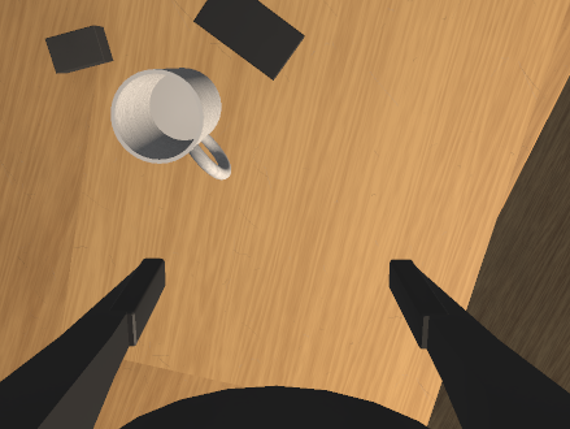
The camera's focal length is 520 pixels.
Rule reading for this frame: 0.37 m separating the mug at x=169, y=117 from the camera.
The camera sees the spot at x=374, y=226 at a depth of 0.396 m.
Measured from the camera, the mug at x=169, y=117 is 0.37 m away.
